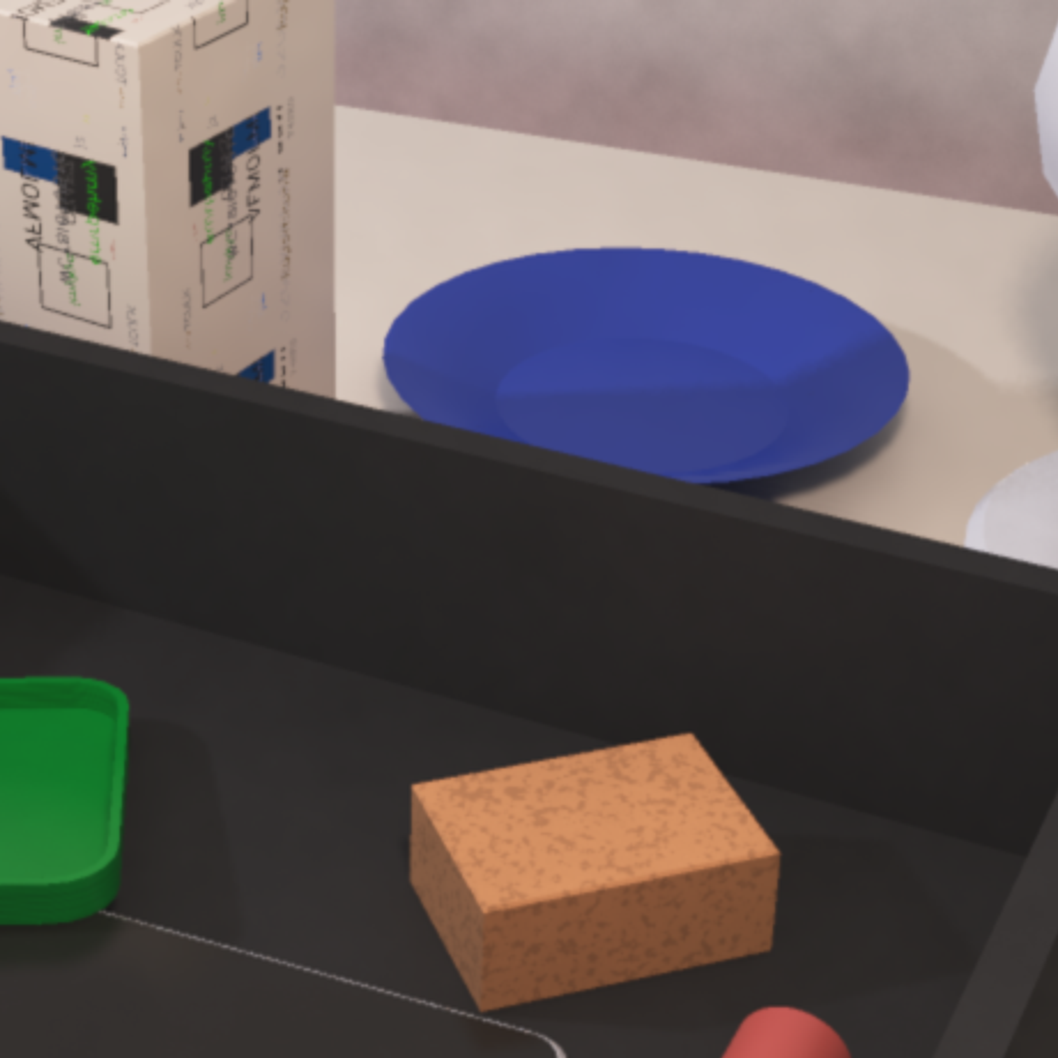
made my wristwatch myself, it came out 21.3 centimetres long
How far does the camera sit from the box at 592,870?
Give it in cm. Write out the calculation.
Real span ≈ 7.7 cm
Opposite edges: (424, 903), (762, 831)
Span in the image = √((762 - 424)² + (903 - 831)²) = 346 px
Focal length ≈ 2700 px
Depth = focal length · real span / span in the image = 2700 · 7.7 / 346 = 60.1 cm
